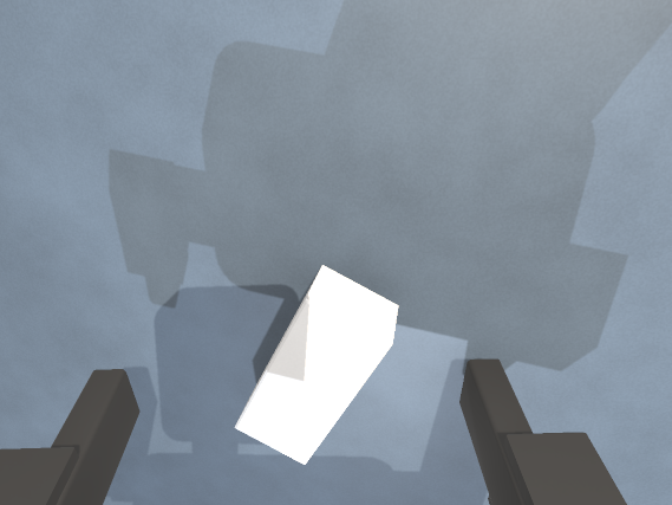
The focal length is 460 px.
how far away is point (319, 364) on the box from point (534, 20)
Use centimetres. 11.1 centimetres.
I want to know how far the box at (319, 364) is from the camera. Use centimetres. 14.4 centimetres.
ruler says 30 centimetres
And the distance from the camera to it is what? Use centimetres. 30 centimetres.
